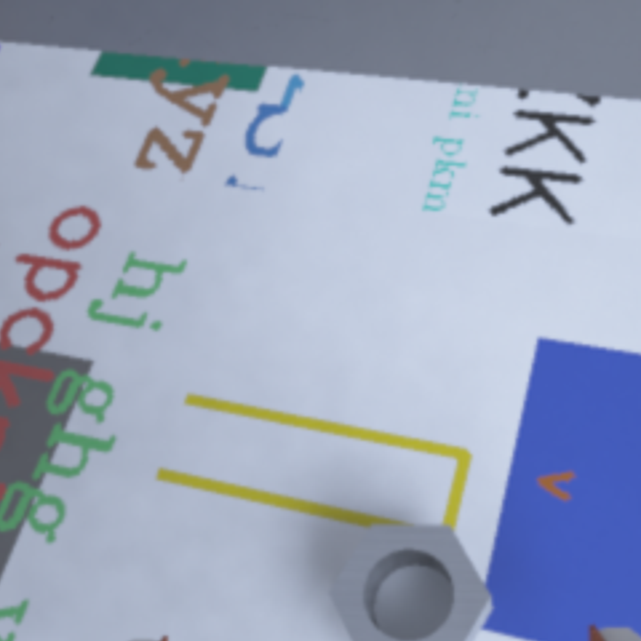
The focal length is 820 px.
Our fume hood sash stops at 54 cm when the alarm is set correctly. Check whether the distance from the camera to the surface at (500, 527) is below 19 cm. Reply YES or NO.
YES.
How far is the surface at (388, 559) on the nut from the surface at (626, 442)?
5 cm.
